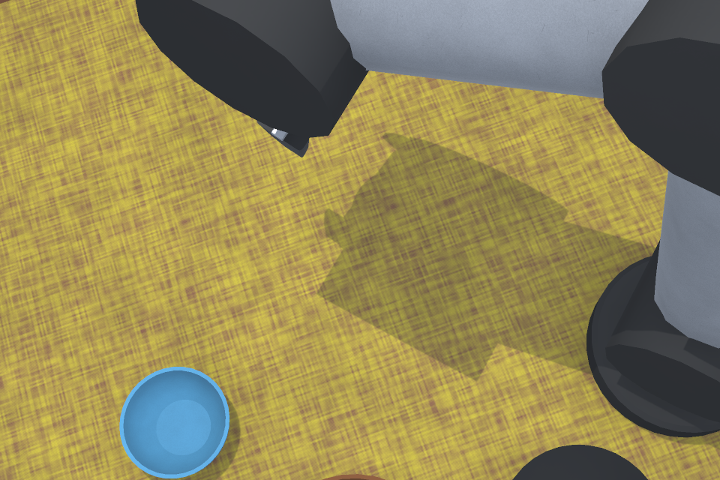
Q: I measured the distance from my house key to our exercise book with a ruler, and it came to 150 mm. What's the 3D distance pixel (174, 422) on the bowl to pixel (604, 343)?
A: approx. 340 mm
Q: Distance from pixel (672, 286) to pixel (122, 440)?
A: approx. 422 mm
